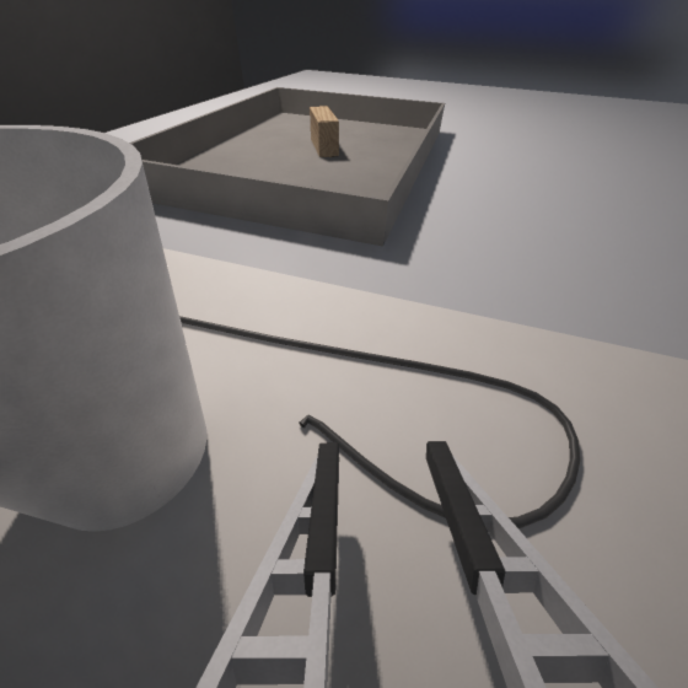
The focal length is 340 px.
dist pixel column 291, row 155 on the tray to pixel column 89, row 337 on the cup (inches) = 13.9
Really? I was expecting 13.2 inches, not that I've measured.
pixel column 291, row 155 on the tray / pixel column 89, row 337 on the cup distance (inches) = 13.9
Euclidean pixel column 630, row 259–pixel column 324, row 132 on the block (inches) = 11
